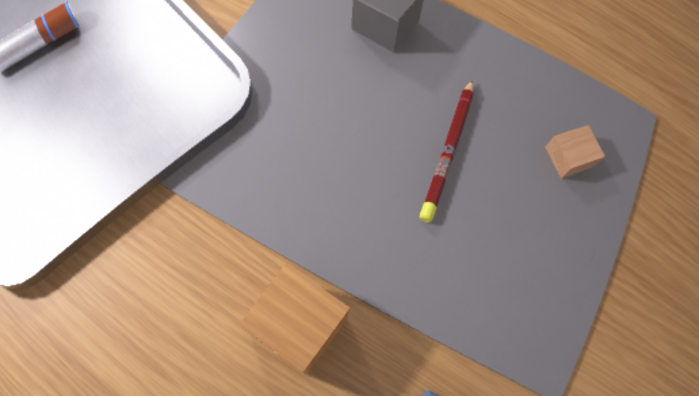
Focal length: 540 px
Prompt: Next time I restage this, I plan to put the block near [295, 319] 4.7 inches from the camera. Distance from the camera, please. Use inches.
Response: 9.7 inches.

